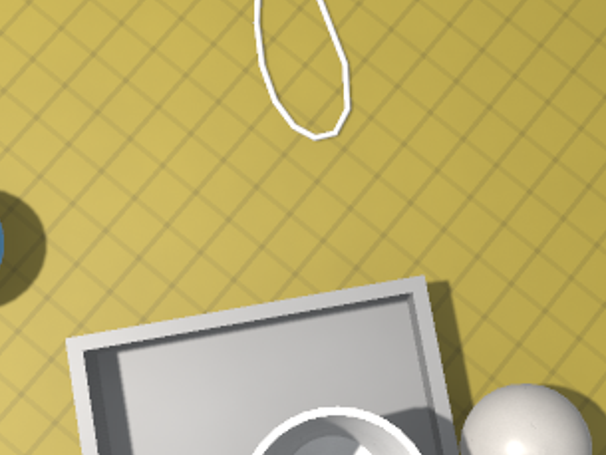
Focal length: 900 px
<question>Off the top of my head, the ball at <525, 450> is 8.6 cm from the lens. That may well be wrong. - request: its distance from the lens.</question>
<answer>35.8 cm from the camera.</answer>
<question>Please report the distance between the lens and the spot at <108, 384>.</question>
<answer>41.8 cm, roughly.</answer>
